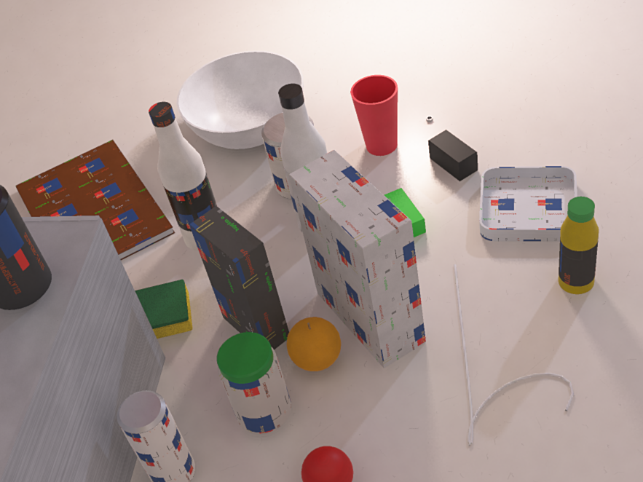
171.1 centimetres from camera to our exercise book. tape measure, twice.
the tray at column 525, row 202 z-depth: 128.4 centimetres
